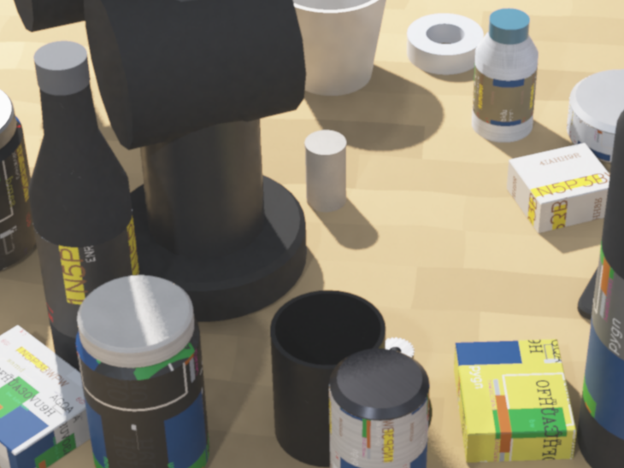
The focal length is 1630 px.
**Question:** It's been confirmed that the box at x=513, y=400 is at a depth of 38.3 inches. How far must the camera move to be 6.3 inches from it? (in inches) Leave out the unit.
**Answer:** 32

